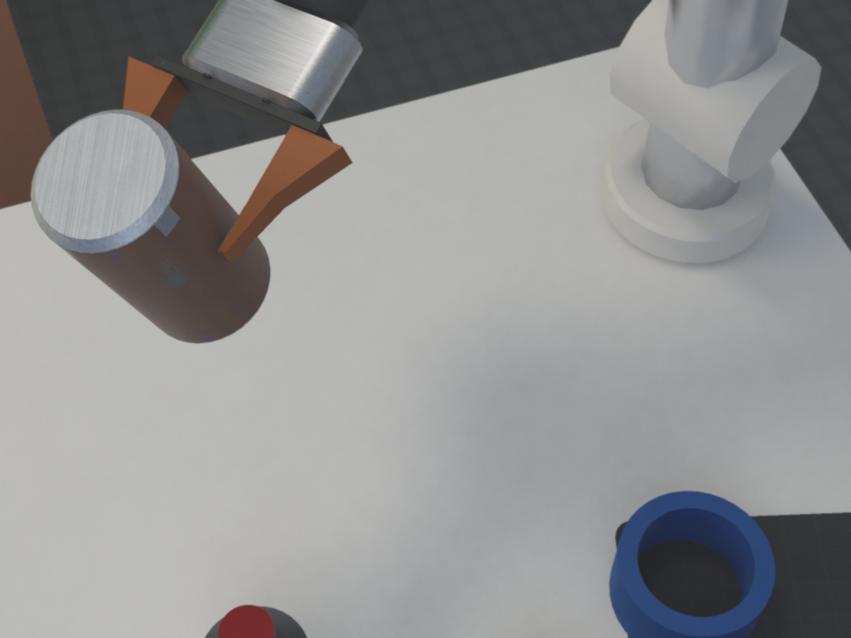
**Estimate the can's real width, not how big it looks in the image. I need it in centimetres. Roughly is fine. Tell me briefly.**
Maybe 6 cm.

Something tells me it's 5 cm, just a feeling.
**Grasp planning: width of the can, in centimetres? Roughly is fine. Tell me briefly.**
Looks like 6 cm.

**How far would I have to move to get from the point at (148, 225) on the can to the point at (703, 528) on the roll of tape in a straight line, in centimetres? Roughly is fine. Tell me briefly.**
I get 49 cm.

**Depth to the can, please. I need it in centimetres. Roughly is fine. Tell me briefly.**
Maybe 55 cm.

